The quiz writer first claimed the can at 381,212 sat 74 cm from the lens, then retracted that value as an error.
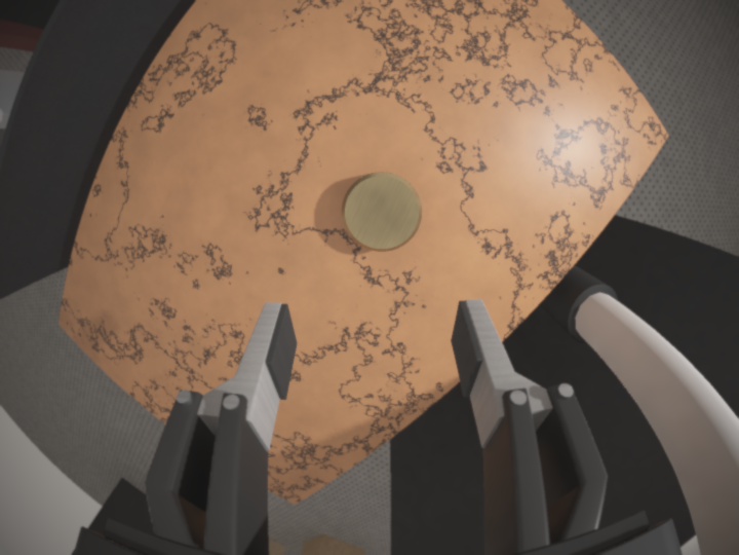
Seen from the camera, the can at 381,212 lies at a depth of 34 cm.
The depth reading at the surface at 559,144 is 33 cm.
